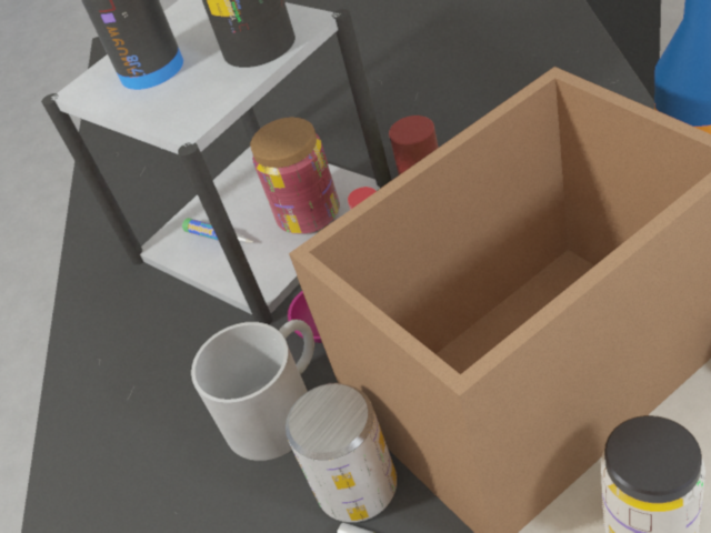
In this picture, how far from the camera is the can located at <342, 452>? 27.7 inches.
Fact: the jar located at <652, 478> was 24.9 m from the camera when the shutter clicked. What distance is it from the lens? That 24.9 m doesn't fit this picture. I'd estimate 24.9 inches.
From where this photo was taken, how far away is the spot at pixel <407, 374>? 25.4 inches.
